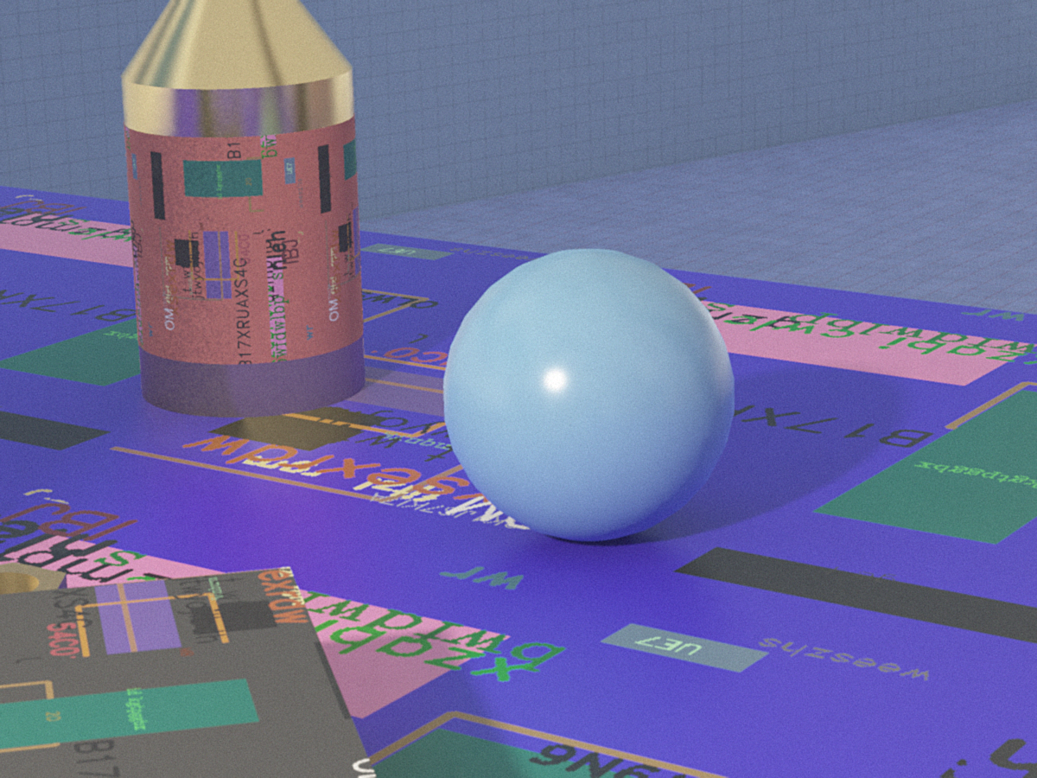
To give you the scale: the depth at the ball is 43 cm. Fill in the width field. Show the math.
Distance ≈ 43.0 cm (your figure)
Endpoints: (444, 395), (734, 395)
Size in pixels = 734 - 444 = 290 px
Focal length ≈ 2600 px
Real size = distance * size in pixels / focal length = 43.0 * 290 / 2600 = 4.8 cm
